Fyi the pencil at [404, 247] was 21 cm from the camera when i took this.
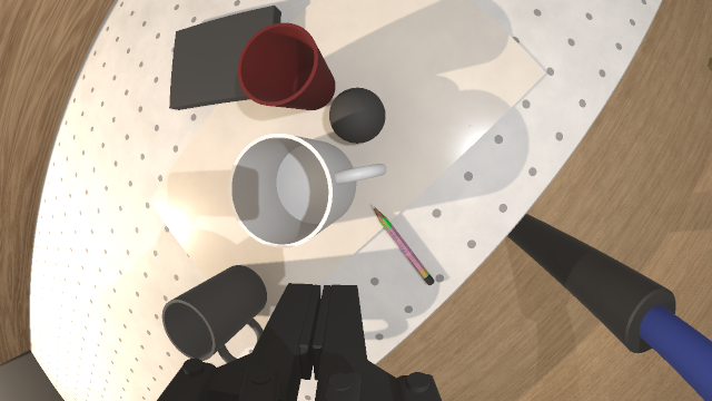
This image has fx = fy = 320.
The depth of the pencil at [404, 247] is 21 cm.
